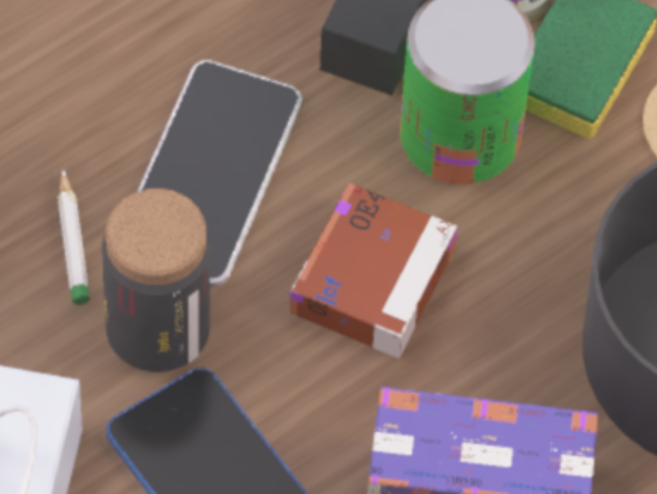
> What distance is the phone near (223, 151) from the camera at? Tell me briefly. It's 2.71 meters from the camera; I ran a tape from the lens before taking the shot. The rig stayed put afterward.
It's 2.71 meters away.
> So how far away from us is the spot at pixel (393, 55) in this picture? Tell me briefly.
Depth: 2.7 meters.
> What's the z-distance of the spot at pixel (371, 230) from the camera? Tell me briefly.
2.65 meters.
